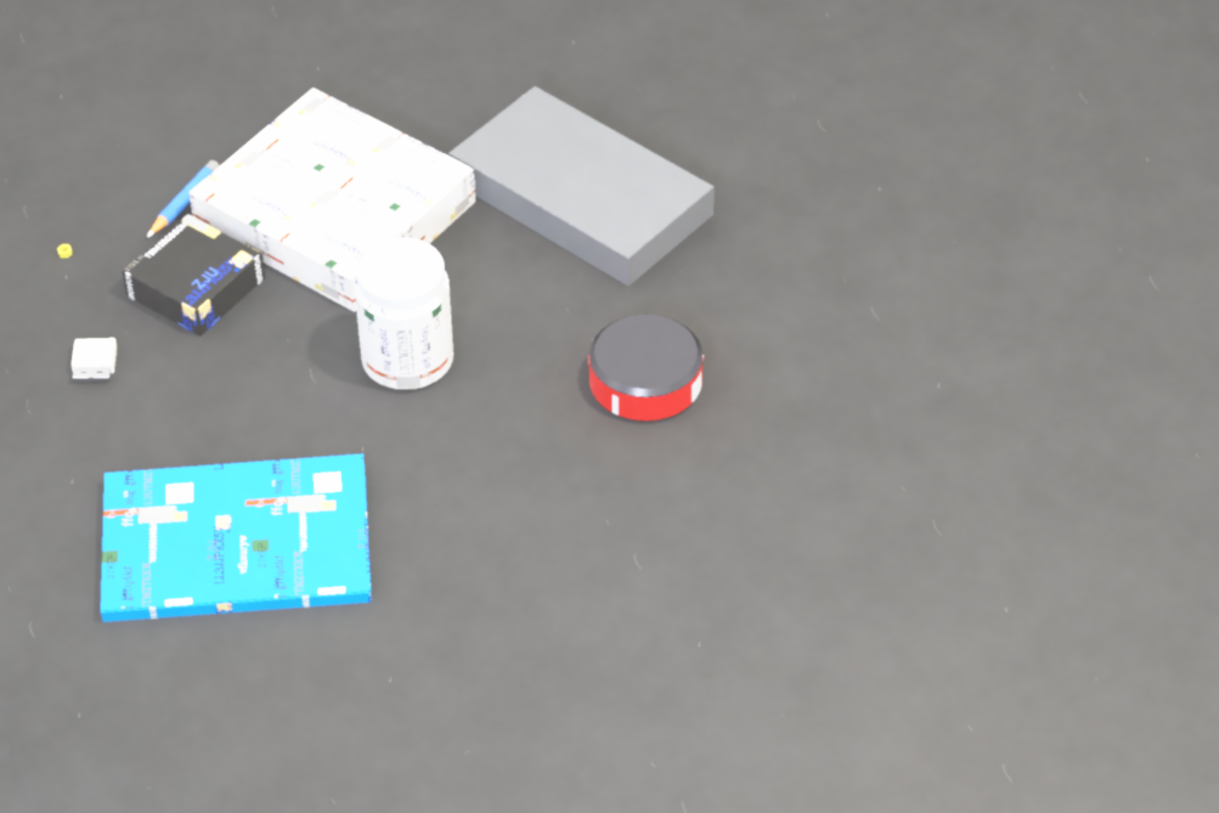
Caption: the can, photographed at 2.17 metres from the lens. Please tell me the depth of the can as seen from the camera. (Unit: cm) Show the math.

Depth = 217.0 cm (from the question)
Answer: 217.0 cm
